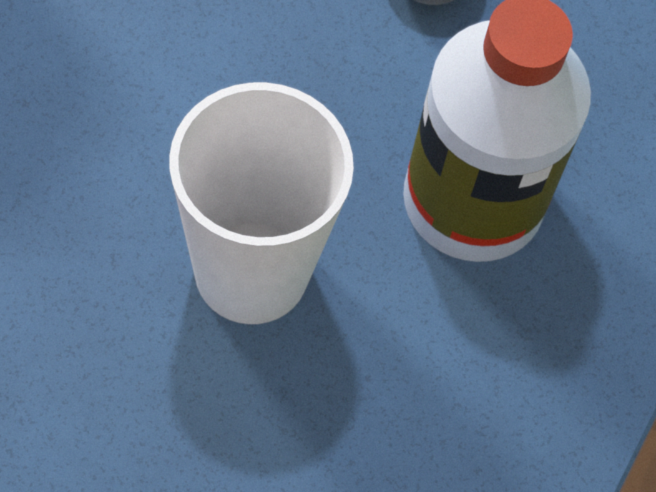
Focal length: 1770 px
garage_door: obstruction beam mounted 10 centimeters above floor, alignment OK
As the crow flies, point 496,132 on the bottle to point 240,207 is 12 centimeters.
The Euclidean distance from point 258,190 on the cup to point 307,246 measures 7 centimeters.
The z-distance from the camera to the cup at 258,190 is 70 centimeters.
